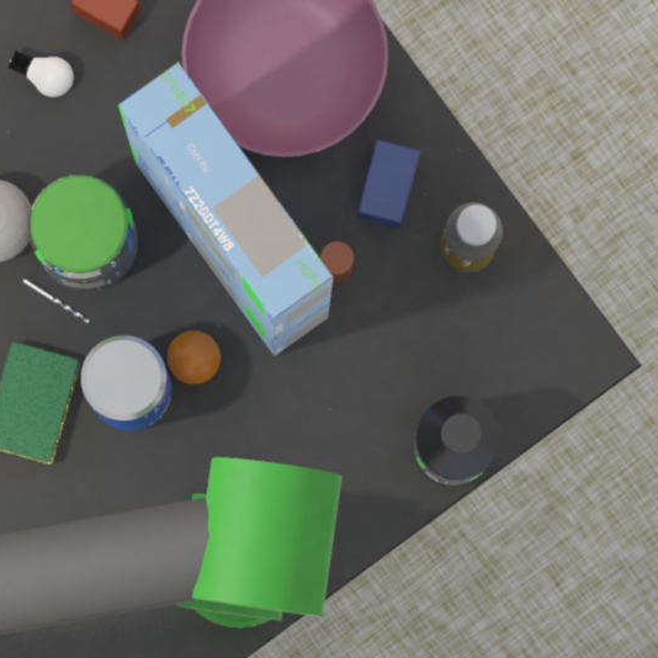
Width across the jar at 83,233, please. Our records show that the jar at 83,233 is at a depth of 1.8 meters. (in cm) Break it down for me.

Distance ≈ 180.0 cm (given)
Edge pixels: (37, 256), (128, 210)
Size in pixels = sqrt((128 - 37)^2 + (256 - 210)^2) = 102 px
Focal length ≈ 3250 px
Real size = distance * size in pixels / focal length = 180.0 * 102 / 3250 = 5.6 cm
